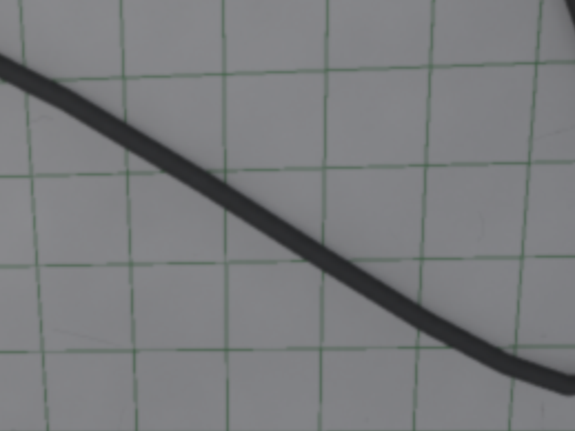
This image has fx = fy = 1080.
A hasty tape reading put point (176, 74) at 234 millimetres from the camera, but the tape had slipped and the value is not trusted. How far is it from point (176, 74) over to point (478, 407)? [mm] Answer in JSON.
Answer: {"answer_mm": 109}
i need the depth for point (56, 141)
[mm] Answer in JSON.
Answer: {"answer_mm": 245}
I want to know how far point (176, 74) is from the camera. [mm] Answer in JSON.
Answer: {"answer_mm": 243}
